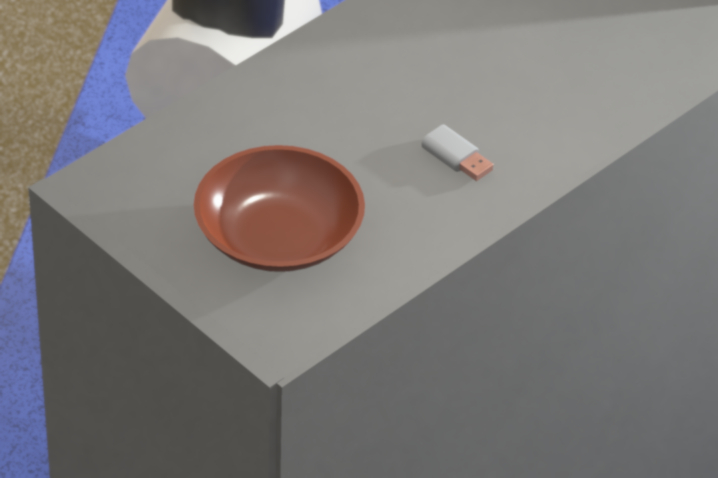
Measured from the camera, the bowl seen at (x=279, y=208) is 141 cm away.
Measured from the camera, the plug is 143 cm away.
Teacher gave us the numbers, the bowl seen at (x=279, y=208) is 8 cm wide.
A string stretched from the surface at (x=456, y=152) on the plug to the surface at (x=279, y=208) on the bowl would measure 9 cm.
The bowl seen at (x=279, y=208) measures 8 cm across.
